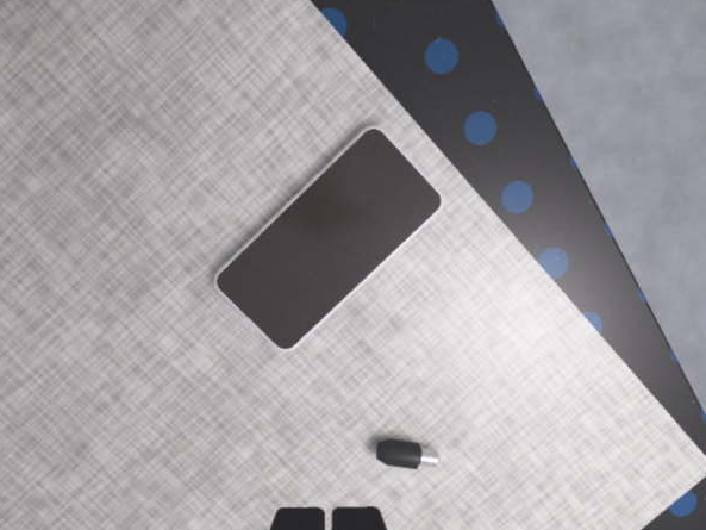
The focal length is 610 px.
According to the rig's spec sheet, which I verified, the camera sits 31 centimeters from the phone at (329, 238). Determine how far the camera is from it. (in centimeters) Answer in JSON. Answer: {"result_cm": 31}
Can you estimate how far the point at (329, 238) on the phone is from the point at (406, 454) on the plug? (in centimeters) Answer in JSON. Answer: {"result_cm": 12.2}
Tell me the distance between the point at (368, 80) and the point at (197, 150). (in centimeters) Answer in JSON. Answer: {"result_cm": 9.4}
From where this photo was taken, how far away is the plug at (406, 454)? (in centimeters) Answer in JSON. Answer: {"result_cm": 32.3}
